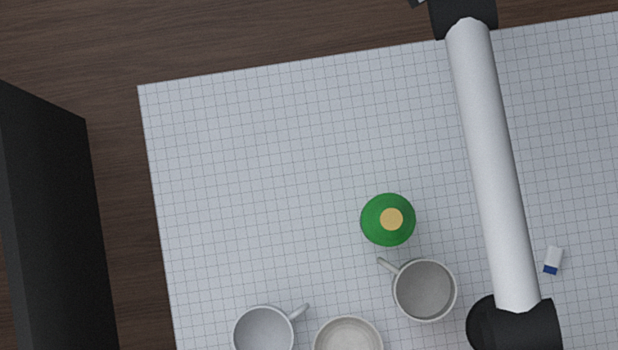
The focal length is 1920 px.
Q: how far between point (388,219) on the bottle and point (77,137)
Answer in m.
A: Approximately 0.92 m
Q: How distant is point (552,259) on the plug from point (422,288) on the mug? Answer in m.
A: Approximately 0.2 m
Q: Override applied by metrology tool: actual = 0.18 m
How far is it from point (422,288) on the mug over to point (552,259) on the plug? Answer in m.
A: 0.18 m
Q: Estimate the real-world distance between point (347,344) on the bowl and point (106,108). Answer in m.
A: Approximately 0.77 m
